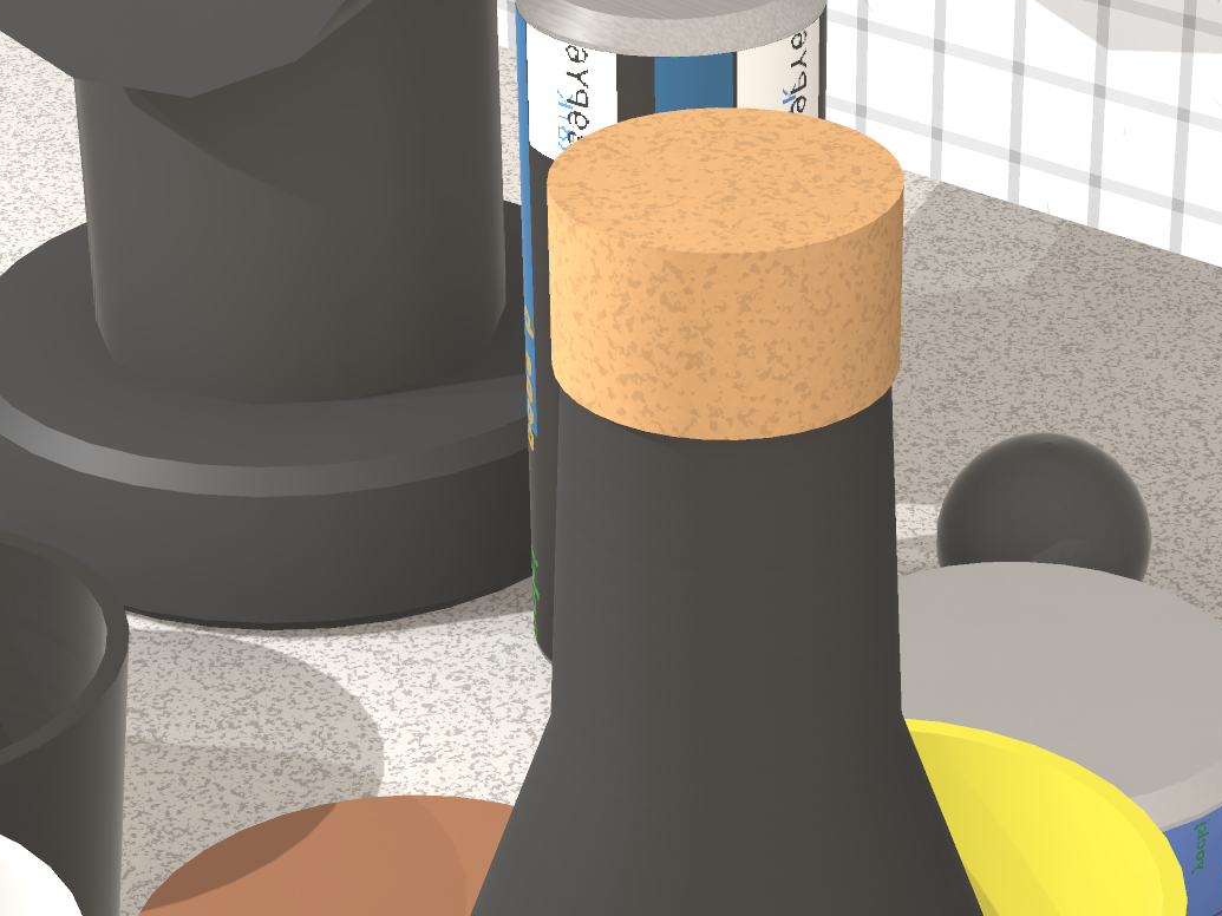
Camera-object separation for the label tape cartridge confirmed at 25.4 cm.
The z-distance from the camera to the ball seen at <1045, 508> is 66 cm.
